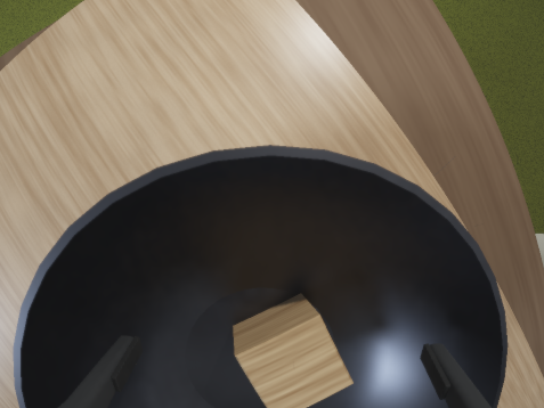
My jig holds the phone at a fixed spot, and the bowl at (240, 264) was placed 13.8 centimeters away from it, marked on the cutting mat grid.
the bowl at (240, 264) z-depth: 13.8 centimeters
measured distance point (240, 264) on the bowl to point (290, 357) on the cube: 4.4 centimeters
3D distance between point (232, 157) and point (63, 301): 7.1 centimeters
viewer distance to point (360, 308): 14.2 centimeters
